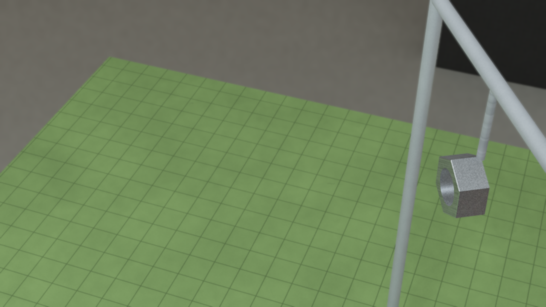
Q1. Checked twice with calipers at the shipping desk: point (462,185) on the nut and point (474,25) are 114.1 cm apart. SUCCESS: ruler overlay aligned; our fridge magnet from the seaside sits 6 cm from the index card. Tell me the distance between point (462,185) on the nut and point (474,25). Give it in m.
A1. 1.141 m

